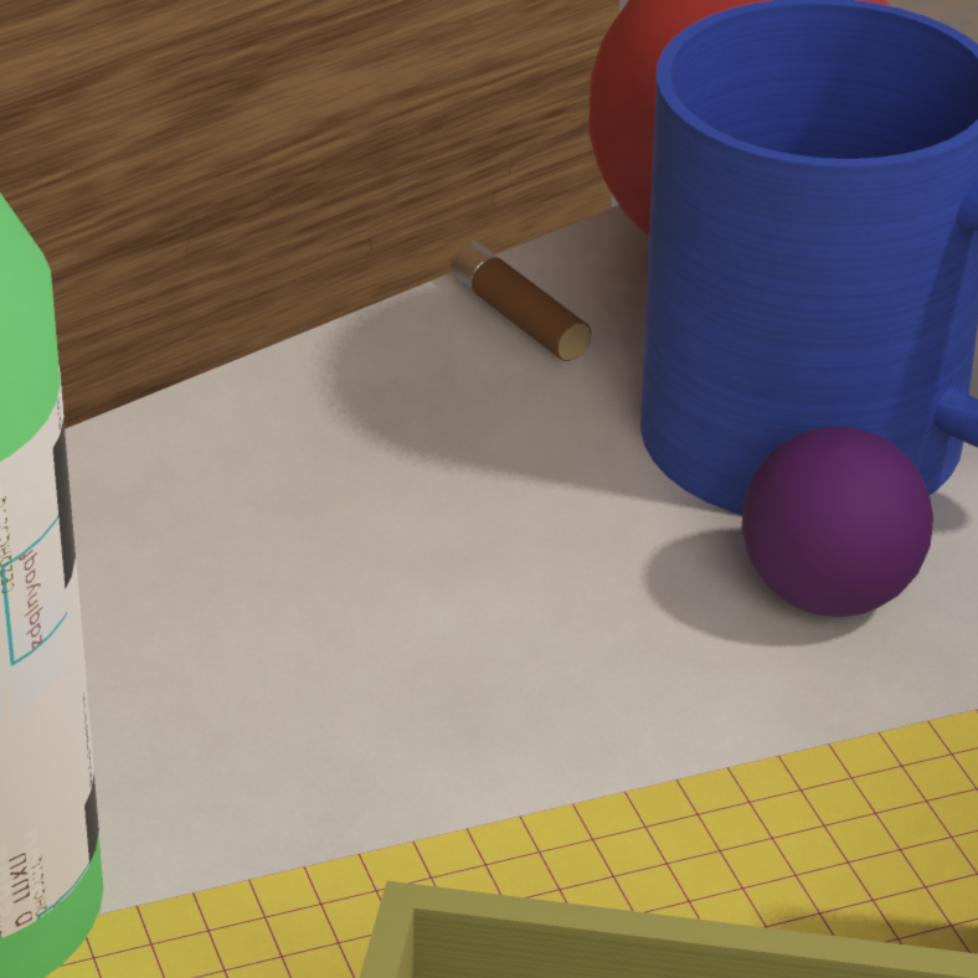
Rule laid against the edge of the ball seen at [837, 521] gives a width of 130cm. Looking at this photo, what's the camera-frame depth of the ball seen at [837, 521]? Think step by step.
130cm can't be right, so I'll go by the picture.
True size: about 3.9 cm
Edge pixels: (770, 454), (904, 589)
Apparent size = sqrt((904 - 770)^2 + (589 - 454)^2) = 190 px
Focal length: about 3140 px
Depth = focal length * true size / apparent size = 3140 * 3.9 / 190 = 64.5 cm
